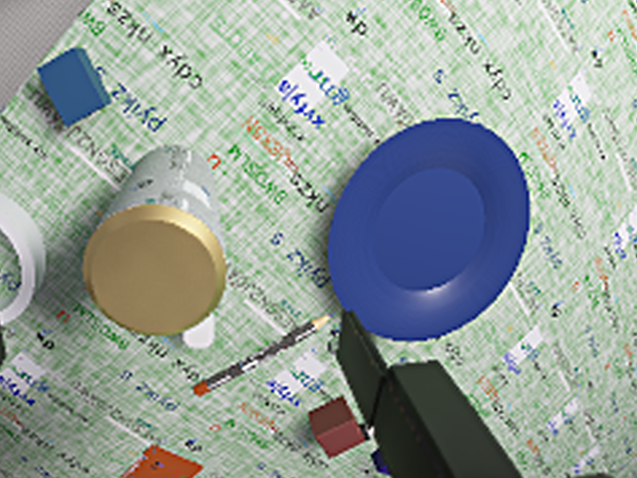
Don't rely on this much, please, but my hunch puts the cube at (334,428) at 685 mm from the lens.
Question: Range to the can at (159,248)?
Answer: 150 mm

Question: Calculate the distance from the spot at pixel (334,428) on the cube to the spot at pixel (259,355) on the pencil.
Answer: 85 mm

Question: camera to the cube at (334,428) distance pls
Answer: 339 mm

